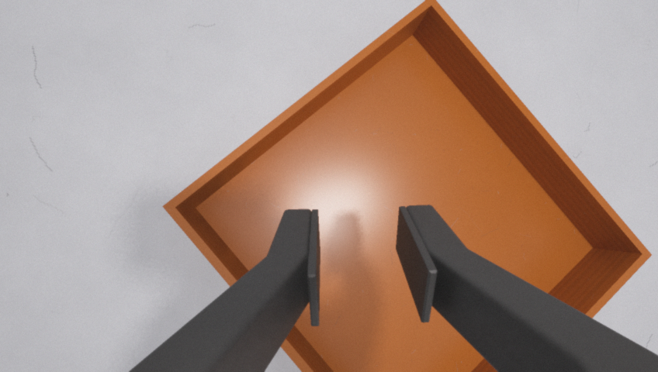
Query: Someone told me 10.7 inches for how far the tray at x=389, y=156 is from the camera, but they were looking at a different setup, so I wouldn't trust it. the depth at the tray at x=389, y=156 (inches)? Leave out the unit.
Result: 7.1
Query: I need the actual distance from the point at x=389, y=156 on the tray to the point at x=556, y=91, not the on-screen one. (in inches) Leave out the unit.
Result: 4.9
